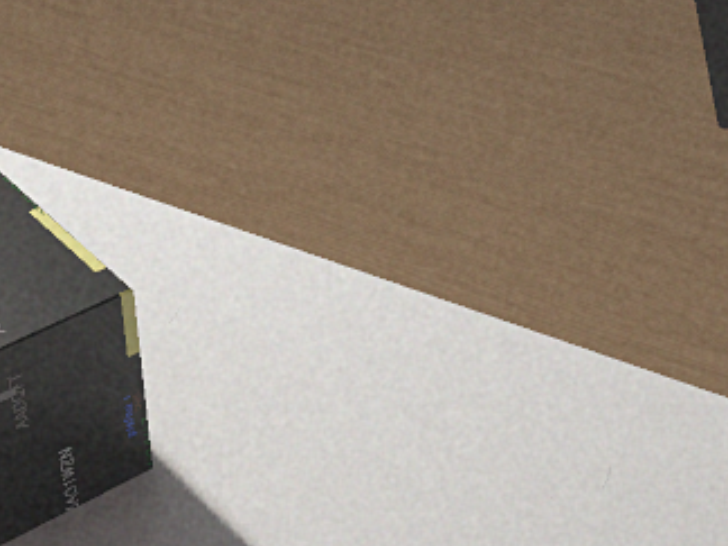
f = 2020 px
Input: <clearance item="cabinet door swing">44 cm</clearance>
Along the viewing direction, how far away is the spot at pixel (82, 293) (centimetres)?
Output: 62.2
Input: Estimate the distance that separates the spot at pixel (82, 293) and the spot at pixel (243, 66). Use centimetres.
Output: 175.9
